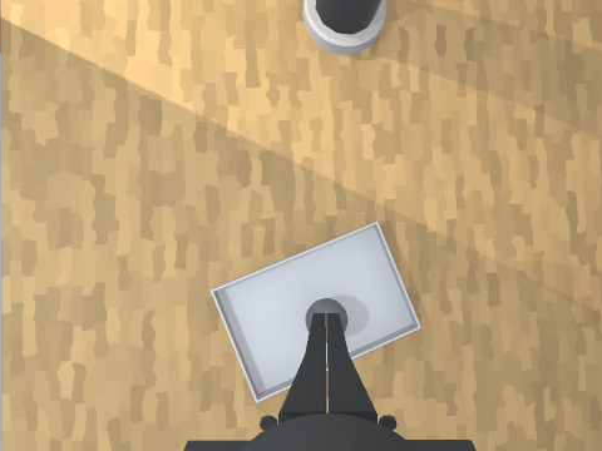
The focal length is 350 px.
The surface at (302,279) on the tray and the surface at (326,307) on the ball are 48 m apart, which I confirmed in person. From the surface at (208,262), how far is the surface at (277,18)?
277mm

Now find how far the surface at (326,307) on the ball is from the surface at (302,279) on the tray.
Roughly 48mm. The 48 m figure must have the wrong number or unit.

